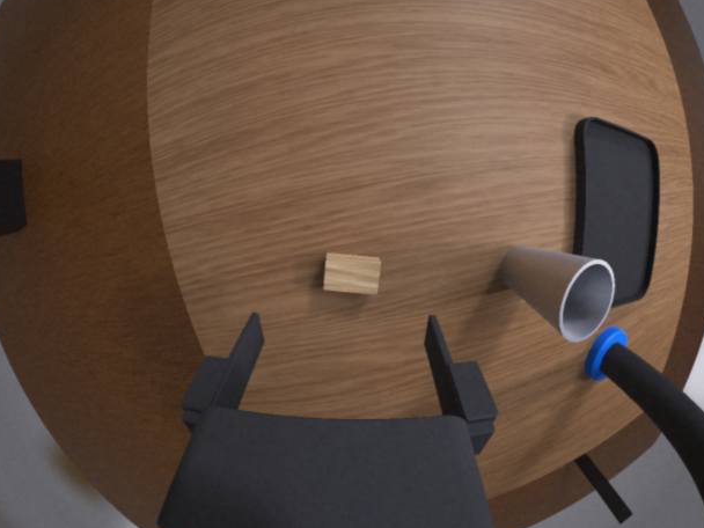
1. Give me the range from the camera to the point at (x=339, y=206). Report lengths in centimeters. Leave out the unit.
24.9
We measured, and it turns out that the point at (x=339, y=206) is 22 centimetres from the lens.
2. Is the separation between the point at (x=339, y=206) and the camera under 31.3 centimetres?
yes
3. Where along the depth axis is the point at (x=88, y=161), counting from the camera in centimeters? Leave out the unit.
89.5
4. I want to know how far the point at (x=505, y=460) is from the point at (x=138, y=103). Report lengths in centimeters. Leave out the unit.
164
